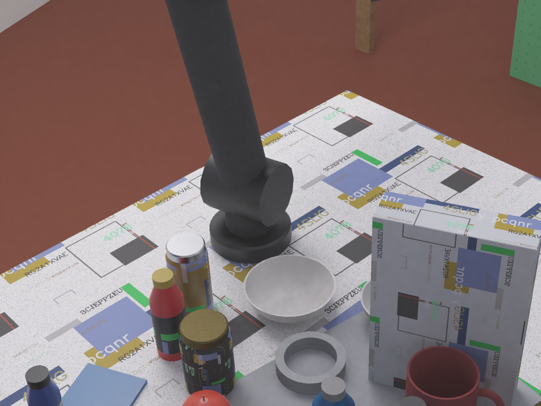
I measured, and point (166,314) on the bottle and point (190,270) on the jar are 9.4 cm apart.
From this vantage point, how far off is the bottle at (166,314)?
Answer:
136.8 cm
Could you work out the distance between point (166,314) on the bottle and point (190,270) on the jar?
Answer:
9.4 cm
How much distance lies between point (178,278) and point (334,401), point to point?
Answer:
37.2 cm
